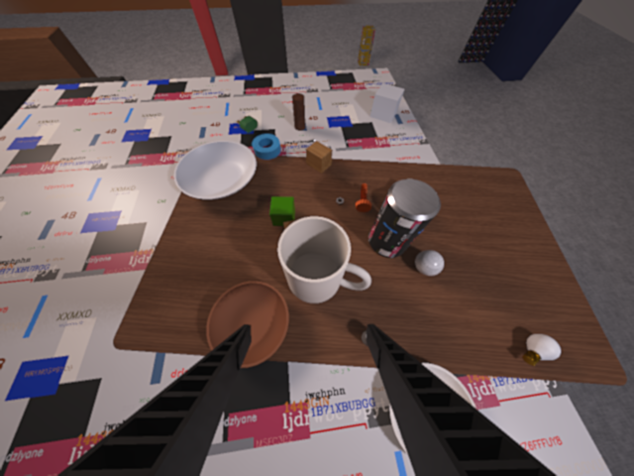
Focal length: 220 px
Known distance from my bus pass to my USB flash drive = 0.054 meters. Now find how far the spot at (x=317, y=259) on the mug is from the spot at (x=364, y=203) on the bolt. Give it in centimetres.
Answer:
13
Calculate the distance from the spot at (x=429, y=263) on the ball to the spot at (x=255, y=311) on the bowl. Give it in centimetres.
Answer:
26.8
